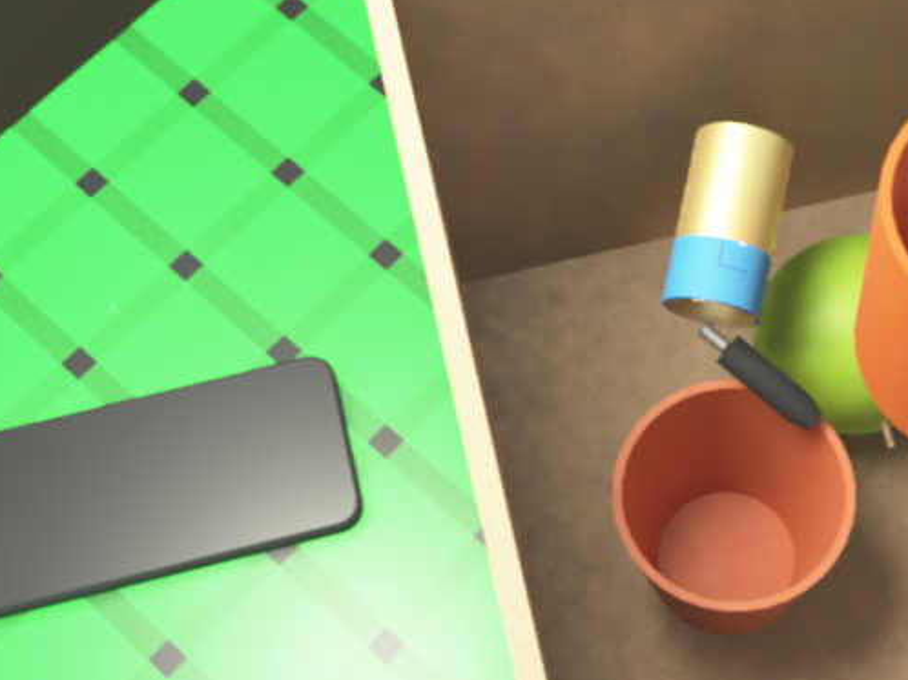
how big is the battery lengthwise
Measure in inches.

2.6 inches

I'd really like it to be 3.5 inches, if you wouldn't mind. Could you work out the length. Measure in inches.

2.6 inches

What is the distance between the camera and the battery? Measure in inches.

23.2 inches

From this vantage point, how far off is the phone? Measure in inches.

27 inches

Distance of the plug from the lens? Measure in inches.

23.9 inches

